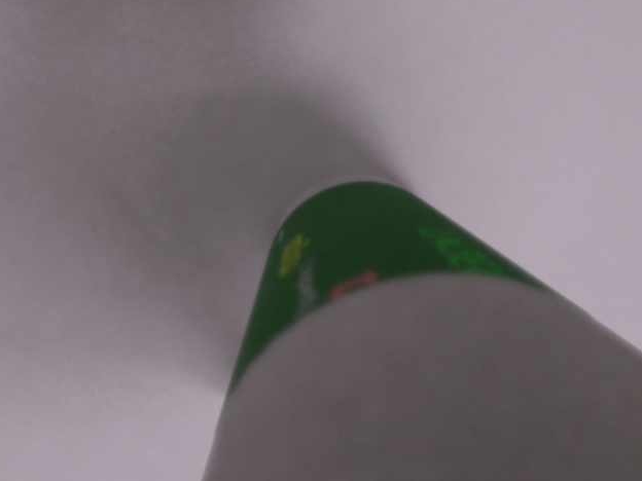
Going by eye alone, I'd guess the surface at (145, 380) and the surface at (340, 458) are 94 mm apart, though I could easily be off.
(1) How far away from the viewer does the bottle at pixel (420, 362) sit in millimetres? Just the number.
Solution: 26
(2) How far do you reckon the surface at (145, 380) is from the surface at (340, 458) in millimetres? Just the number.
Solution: 120
